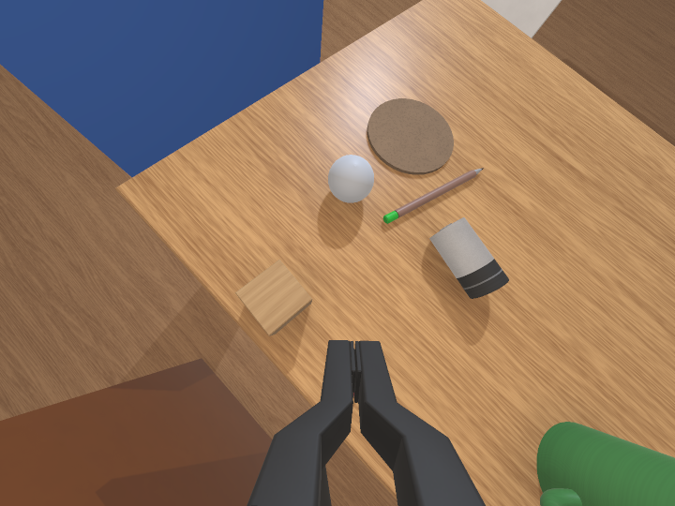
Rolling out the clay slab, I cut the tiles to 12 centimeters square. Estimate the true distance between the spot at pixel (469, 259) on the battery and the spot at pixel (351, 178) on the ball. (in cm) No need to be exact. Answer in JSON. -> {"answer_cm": 11}
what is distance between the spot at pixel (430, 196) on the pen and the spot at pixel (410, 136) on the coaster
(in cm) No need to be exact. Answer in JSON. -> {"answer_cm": 7}
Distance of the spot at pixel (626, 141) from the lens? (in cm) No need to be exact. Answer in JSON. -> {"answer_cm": 30}
